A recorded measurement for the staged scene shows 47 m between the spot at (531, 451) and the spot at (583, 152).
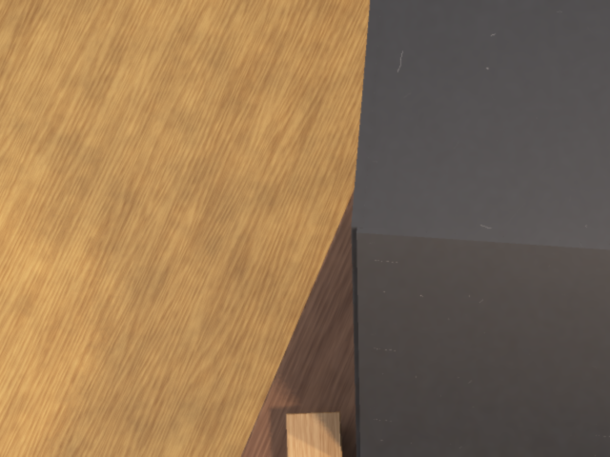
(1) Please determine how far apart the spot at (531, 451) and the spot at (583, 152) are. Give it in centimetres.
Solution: 47 m can't be right. It looks like about 47cm.
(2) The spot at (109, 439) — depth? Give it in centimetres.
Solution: ~260cm
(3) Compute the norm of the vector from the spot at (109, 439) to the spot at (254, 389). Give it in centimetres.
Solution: ~19cm
